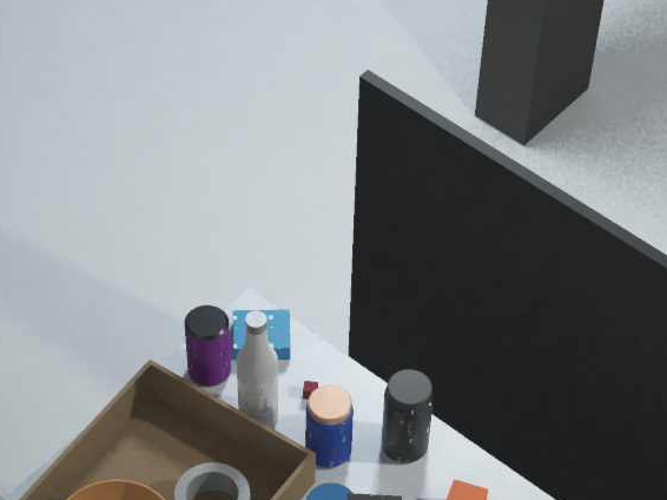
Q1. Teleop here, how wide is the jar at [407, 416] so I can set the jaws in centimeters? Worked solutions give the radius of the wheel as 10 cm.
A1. 7

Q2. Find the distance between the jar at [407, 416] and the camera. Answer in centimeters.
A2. 271

